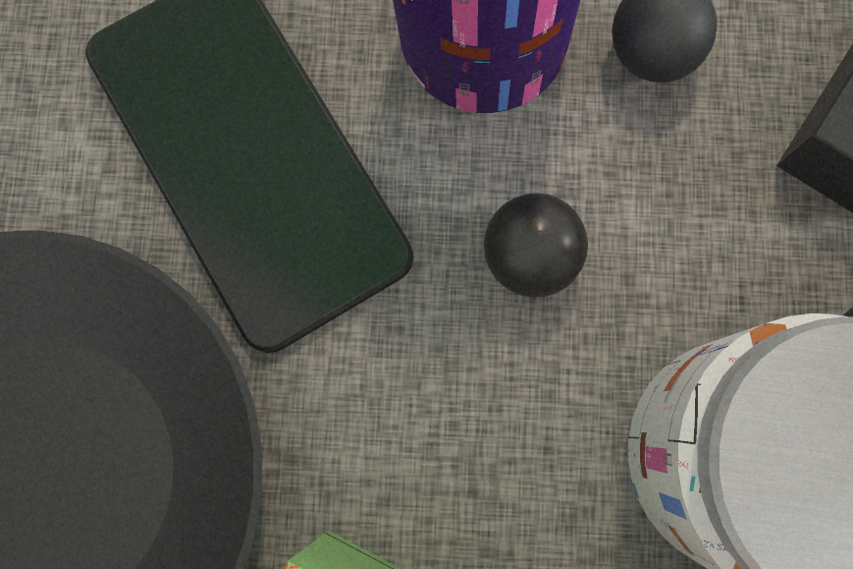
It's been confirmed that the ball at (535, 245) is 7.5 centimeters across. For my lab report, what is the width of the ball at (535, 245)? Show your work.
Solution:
True span = 7.5 cm (your figure)
Answer: 7.5 cm
